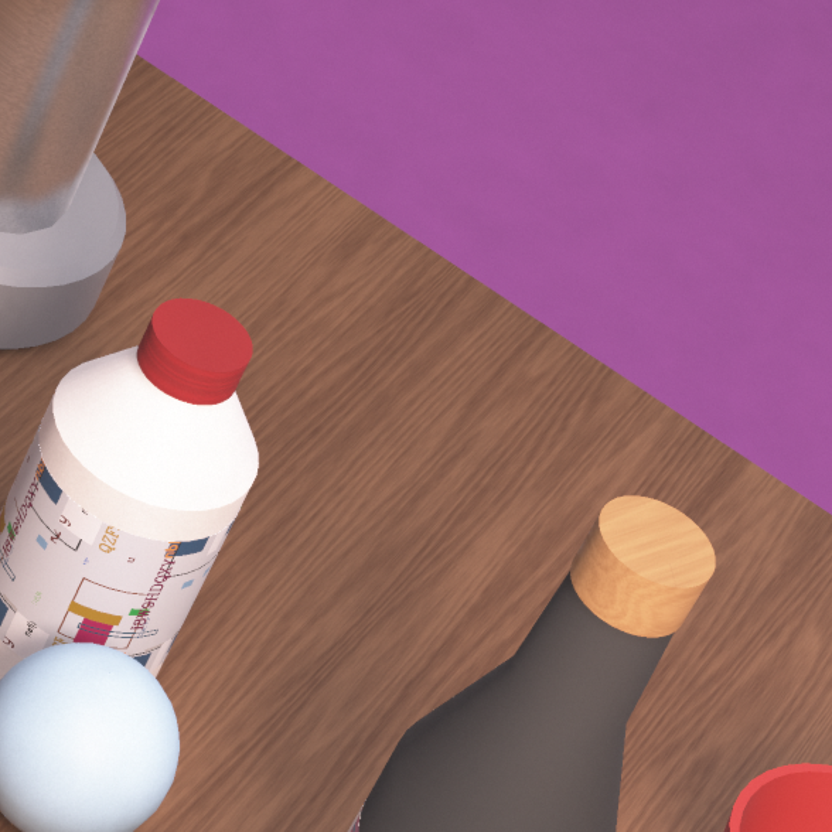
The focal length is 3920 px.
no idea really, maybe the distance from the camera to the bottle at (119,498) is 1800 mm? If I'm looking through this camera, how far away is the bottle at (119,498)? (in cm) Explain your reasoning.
True size ≈ 6.1 cm
Edges: (25, 458), (219, 547)
Size in the image = √((219 - 25)² + (547 - 458)²) = 213 px
Distance from the camera = focal length × true size / size in the image = 3920 × 6.1 / 213 = 112.3 cm
